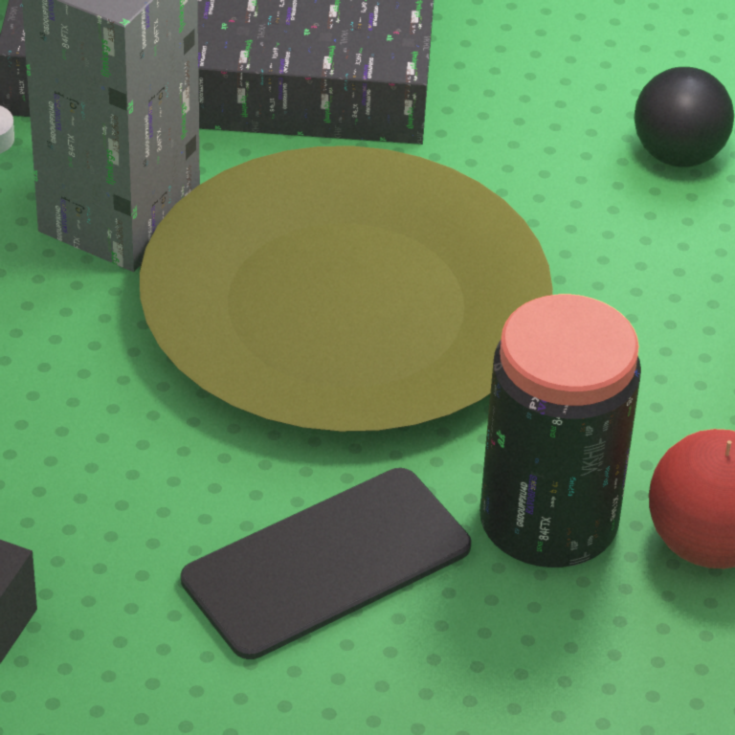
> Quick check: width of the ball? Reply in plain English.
0.07 m wide.
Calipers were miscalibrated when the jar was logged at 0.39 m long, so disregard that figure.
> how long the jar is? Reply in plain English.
0.16 m or so.
